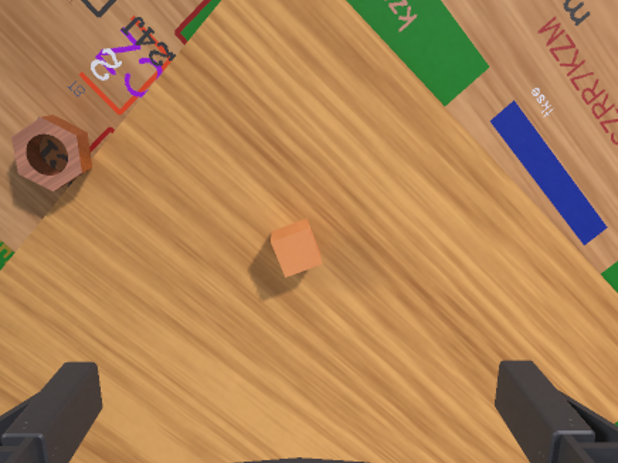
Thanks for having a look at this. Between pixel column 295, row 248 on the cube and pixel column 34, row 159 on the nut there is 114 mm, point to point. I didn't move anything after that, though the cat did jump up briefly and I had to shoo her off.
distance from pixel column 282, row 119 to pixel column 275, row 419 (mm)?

Around 149mm

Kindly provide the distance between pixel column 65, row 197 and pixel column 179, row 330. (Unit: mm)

Around 79mm

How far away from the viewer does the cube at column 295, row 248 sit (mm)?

Around 236mm

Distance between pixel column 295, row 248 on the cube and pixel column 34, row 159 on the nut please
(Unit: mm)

114mm

